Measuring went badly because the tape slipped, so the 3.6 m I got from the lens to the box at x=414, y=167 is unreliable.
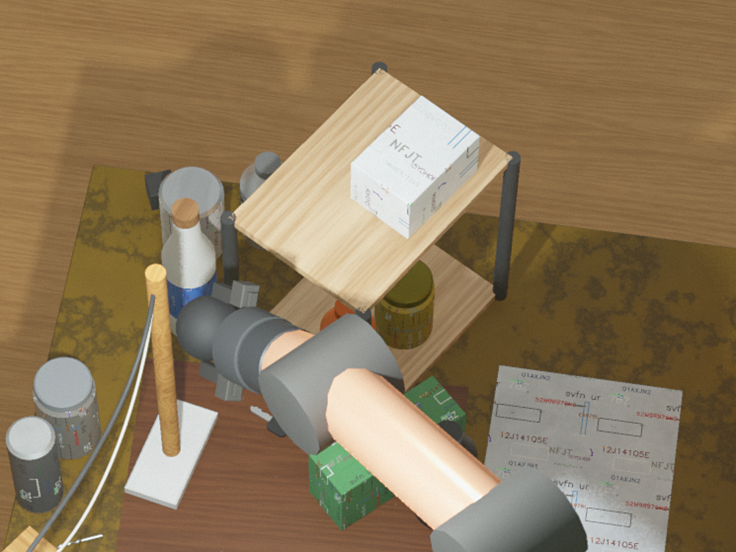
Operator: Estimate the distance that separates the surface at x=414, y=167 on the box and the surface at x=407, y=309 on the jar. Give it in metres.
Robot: It's about 0.25 m.
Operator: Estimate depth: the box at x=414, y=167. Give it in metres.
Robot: 3.14 m.
